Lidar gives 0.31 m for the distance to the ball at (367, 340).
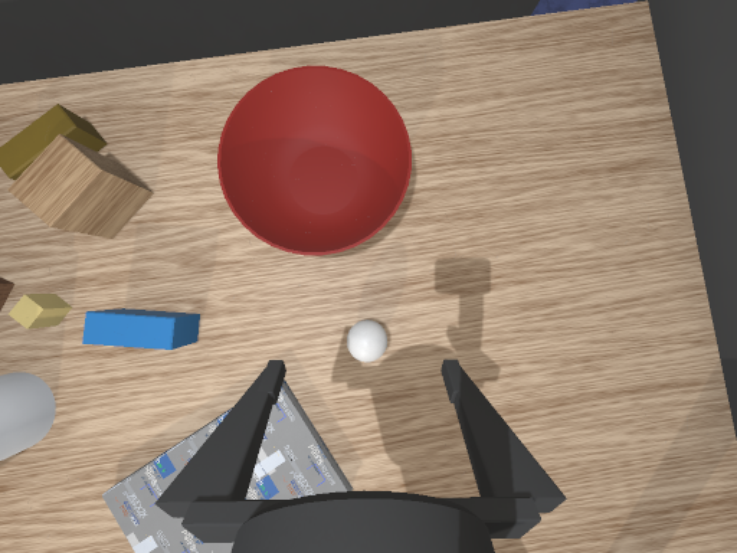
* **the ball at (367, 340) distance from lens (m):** 0.31
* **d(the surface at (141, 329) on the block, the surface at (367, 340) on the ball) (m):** 0.28
